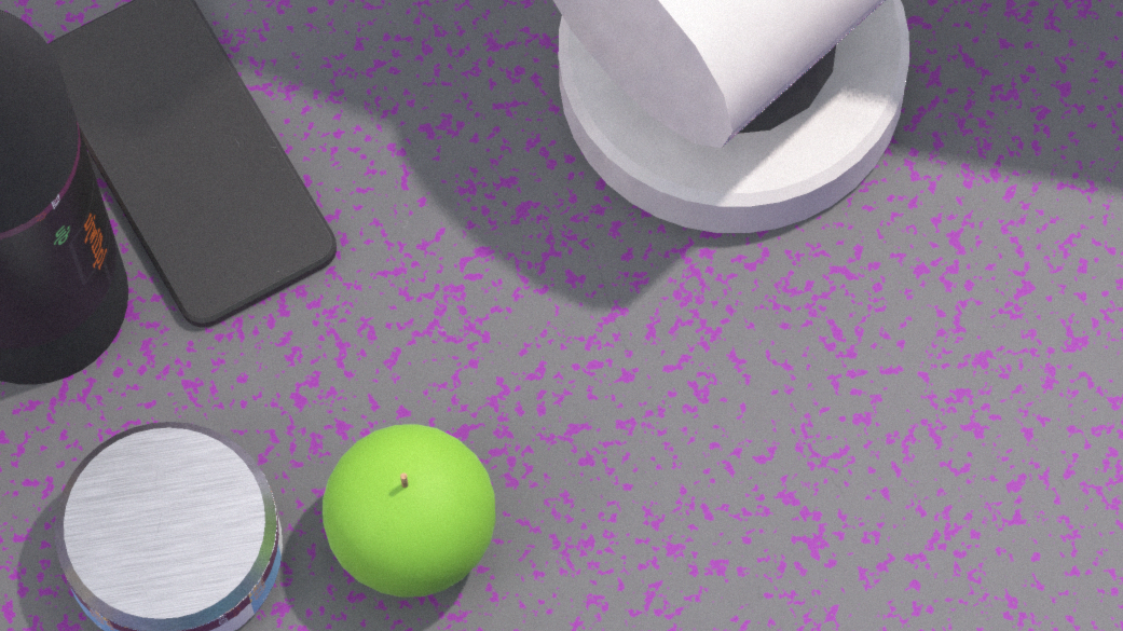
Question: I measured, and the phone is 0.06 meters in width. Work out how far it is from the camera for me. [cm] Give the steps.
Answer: True span = 6.0 cm (as stated)
Endpoints: (114, 197), (261, 112)
Apparent span = sqrt((261 - 114)**2 + (197 - 112)**2) = 170 px
Focal length ~ 3760 px
Distance = focal length * true span / apparent span = 3760 * 6.0 / 170 = 132.7 cm
